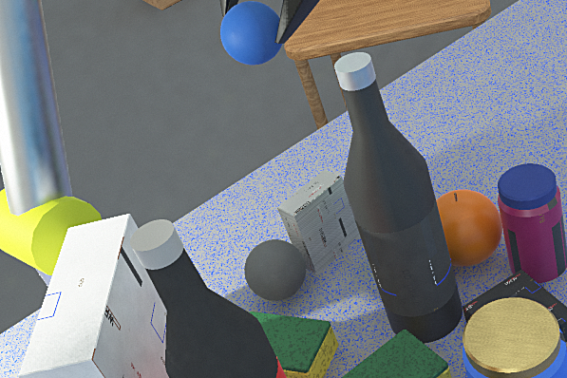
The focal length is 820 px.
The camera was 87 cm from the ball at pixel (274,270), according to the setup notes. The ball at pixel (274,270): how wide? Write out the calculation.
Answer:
Depth: about 87.0 cm, as given
Edge pixels: (253, 291), (297, 247)
Apparent span = sqrt((297 - 253)^2 + (291 - 247)^2) = 62 px
Physical span = depth * apparent span / focal length = 87.0 * 62 / 820 = 6.6 cm
